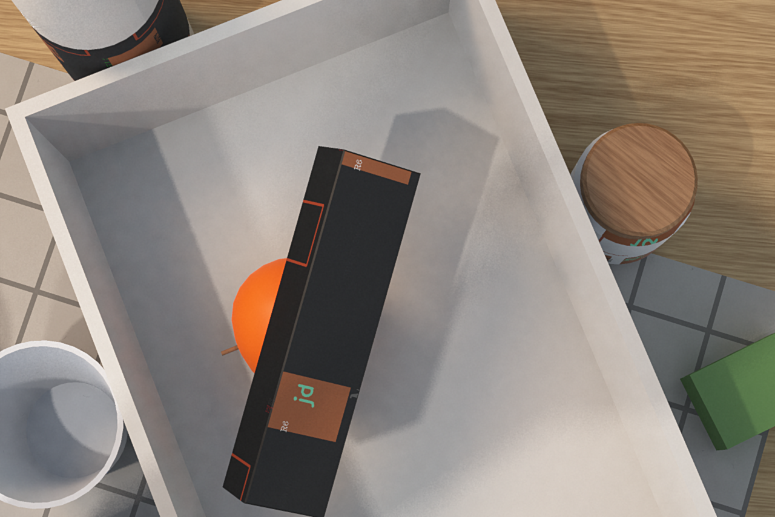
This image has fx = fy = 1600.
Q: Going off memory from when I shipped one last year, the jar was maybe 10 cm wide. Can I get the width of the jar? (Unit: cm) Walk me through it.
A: Distance from the camera ~ 85.4 cm
Edges: (586, 211), (695, 164)
Size in pixels = sqrt((695 - 586)**2 + (211 - 164)**2) = 119 px
Real size = distance from the camera * size in pixels / focal length = 85.4 * 119 / 1600 = 6.4 cm
